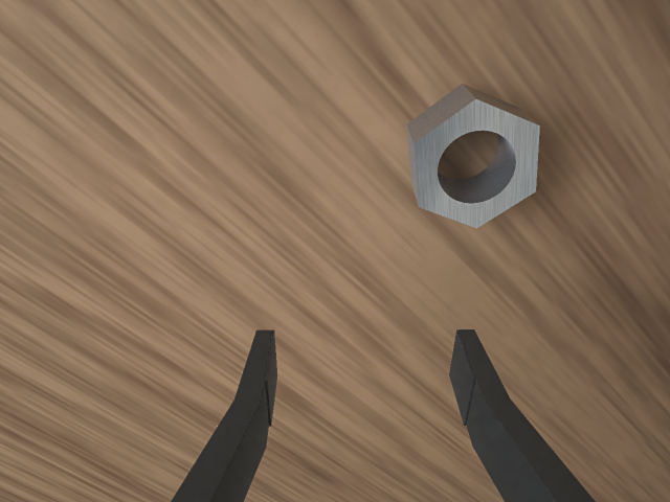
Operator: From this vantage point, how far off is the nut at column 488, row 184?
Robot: About 17.2 cm.
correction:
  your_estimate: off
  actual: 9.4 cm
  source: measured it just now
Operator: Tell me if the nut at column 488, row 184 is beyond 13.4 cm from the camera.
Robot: No.
